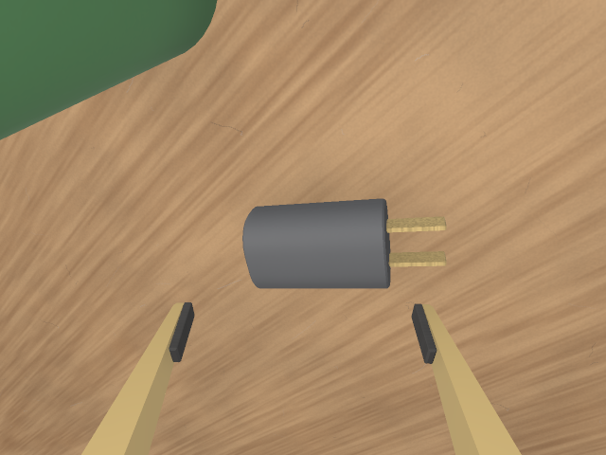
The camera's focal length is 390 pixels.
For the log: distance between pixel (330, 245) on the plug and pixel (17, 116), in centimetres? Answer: 8.1 centimeters.
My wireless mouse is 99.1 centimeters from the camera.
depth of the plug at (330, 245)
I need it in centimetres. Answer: 11.7 centimeters.
